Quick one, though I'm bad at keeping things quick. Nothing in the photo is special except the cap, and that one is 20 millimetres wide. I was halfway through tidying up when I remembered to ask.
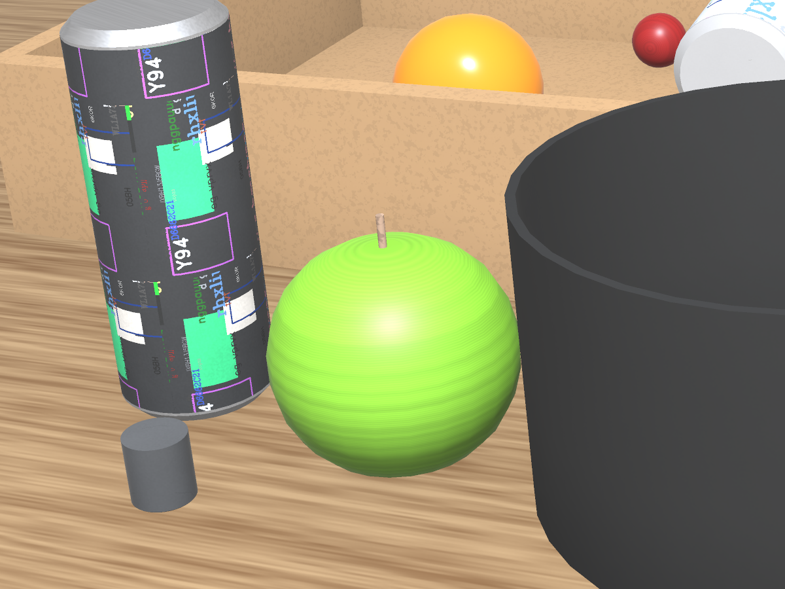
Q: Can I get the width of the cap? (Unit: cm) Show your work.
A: Physical size = 2.0 cm, as given
No estimate is needed, so the answer is 2.0 cm.
